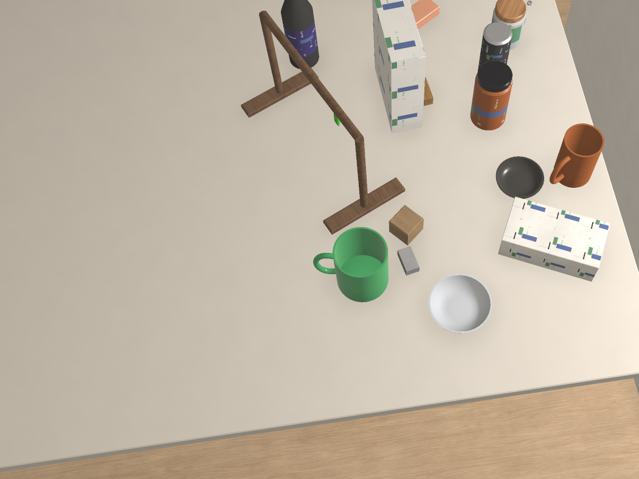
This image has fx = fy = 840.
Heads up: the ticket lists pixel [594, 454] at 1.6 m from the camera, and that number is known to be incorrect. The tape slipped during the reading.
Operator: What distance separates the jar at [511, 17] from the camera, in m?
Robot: 1.57
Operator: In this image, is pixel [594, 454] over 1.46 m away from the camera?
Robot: Yep.
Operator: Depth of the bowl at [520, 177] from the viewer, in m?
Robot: 1.53
